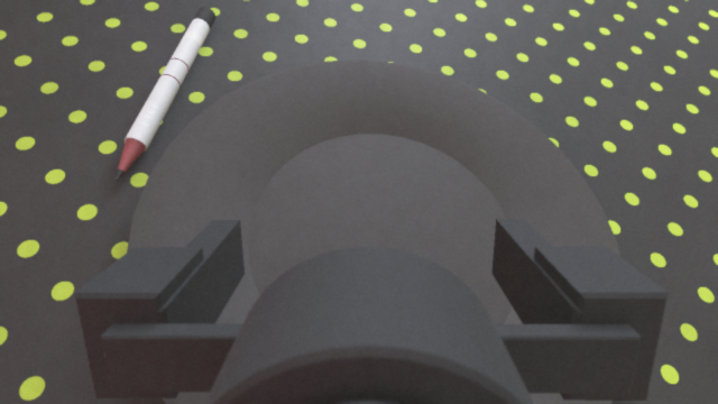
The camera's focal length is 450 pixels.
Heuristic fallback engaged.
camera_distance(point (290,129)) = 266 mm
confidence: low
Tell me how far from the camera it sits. Around 255 mm
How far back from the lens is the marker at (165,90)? Around 255 mm
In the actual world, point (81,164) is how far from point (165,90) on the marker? Around 59 mm
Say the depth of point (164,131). Around 253 mm
